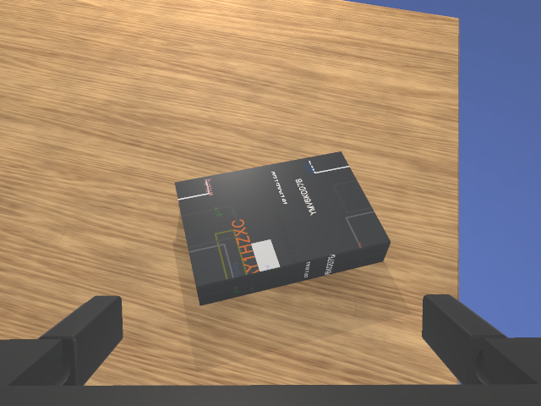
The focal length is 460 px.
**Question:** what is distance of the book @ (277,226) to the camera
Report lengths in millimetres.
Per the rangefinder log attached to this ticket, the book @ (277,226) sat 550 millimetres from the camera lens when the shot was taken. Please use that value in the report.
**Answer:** 550

